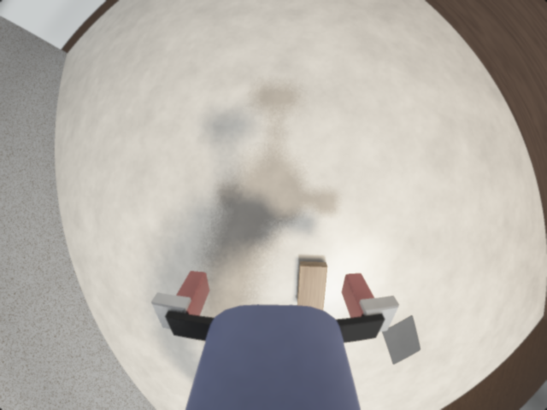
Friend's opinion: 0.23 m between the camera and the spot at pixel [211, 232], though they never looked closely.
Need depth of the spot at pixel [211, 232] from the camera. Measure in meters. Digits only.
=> 0.289
